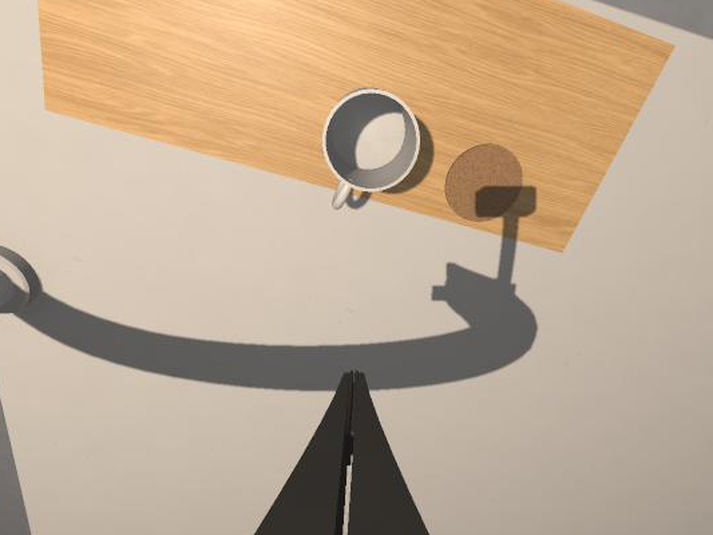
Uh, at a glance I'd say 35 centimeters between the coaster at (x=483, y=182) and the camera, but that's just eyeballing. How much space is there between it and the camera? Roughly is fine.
Somewhere near 46 centimeters.
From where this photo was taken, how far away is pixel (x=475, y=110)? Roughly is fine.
Somewhere near 43 centimeters.
